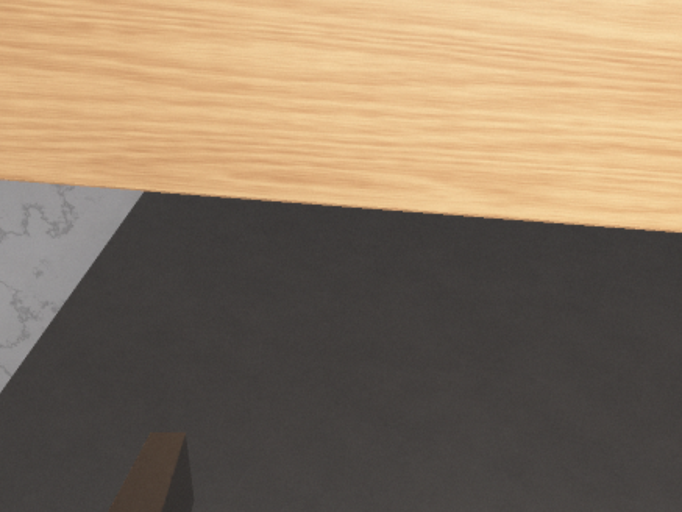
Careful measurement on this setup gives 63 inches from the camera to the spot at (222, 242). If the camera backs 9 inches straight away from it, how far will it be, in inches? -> 72
